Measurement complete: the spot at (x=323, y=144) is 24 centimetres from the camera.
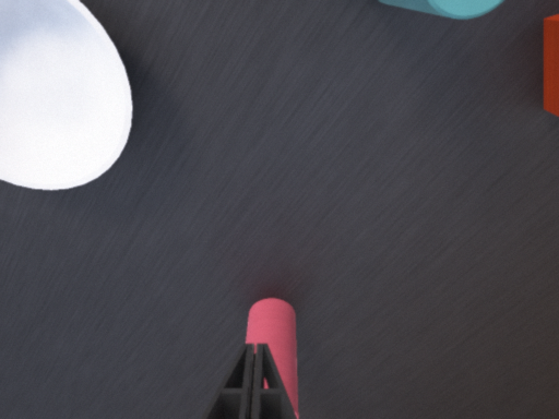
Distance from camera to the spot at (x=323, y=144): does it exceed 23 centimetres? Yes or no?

yes

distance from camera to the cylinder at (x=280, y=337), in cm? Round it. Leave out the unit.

27

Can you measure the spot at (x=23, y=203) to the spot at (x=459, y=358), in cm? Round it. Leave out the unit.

35

